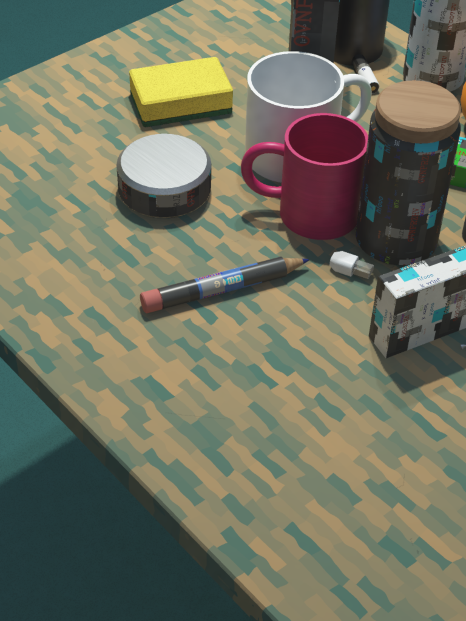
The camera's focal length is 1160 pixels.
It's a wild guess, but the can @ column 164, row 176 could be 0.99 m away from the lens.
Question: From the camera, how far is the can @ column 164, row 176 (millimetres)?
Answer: Relative to the camera, the can @ column 164, row 176 sits at a depth of 1024 millimetres.

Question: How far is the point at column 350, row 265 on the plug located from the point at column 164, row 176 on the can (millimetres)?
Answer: Going straight from the point at column 350, row 265 on the plug to the point at column 164, row 176 on the can covers 184 millimetres.

